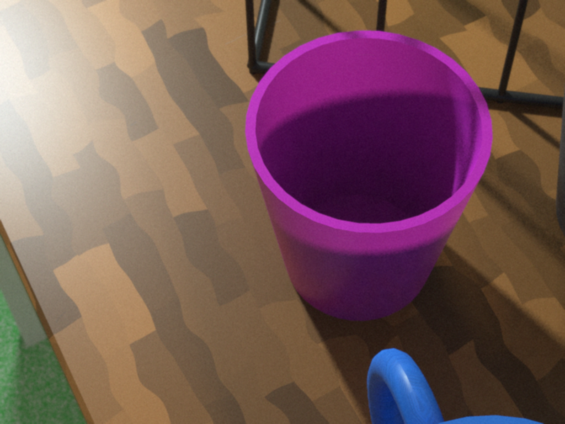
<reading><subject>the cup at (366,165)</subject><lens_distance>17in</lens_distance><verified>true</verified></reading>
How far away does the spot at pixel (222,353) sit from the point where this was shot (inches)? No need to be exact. ~16in
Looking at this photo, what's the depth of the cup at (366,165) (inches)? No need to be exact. 17in
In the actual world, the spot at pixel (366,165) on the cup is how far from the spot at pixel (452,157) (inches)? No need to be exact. ~2in
